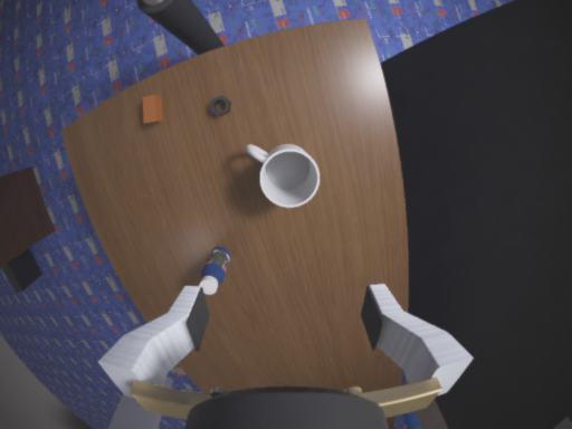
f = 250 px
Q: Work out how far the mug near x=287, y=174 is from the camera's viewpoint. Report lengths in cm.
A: 45 centimeters.
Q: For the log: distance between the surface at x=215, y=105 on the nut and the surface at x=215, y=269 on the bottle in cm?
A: 28.6 centimeters.
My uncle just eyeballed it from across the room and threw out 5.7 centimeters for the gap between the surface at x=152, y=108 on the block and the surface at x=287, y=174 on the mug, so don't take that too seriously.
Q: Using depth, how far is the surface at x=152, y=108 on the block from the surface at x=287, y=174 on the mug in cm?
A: 27.4 centimeters.
